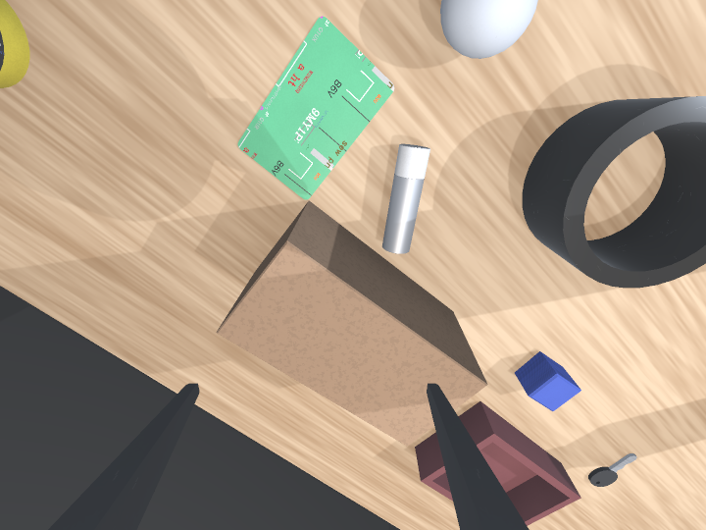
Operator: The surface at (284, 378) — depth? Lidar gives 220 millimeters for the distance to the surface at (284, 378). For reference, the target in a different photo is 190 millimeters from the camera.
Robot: The depth is 220 millimeters.
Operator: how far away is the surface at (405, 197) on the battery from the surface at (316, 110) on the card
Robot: 57 millimeters
